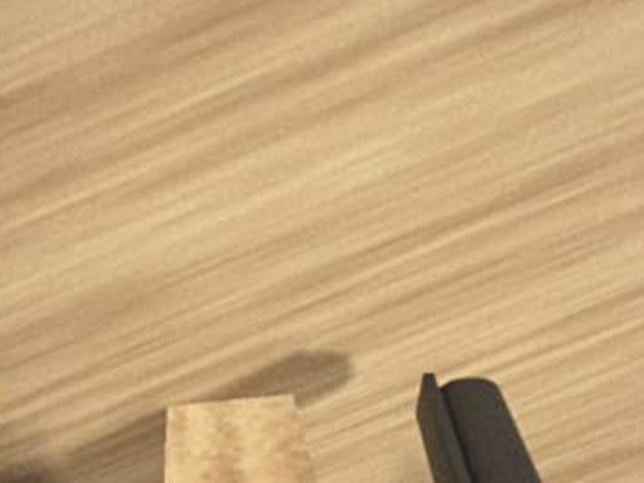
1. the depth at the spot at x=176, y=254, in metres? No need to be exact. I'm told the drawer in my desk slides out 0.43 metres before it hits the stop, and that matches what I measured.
Maybe 0.12 metres.
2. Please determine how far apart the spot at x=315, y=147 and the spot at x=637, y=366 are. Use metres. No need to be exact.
Looks like 0.1 metres.
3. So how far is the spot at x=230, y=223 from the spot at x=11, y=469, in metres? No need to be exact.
About 0.08 metres, straight-line.
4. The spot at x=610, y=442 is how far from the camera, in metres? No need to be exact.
I'd estimate 0.16 metres.
